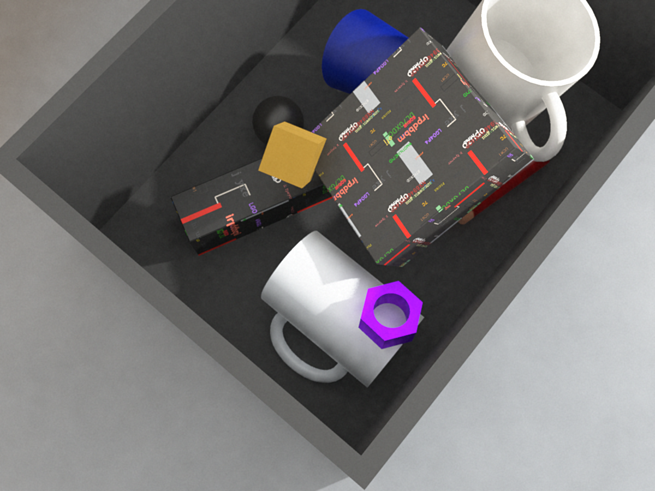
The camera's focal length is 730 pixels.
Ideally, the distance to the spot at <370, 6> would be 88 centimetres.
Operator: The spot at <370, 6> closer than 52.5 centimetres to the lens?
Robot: No
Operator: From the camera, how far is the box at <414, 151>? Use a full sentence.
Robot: The camera is separated from the box at <414, 151> by 49.2 centimetres.
